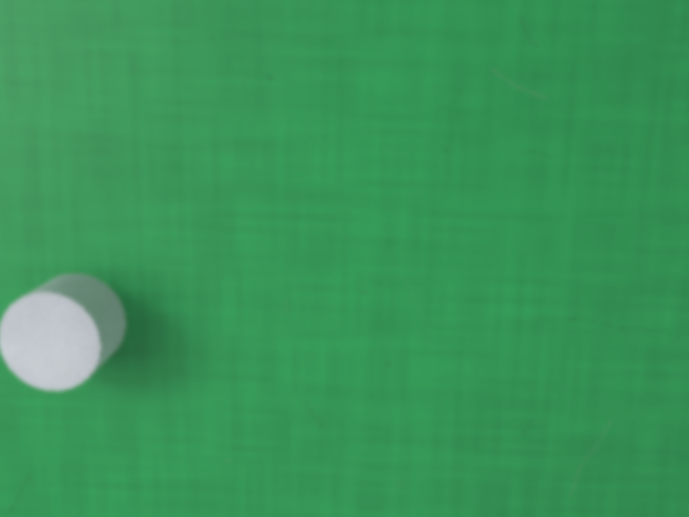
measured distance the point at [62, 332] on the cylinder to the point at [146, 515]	0.07 m
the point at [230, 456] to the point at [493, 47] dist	0.14 m
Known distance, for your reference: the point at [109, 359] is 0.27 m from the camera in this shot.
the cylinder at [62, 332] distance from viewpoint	0.25 m
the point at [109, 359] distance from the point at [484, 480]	0.11 m
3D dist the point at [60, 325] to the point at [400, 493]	0.1 m
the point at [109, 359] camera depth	0.27 m
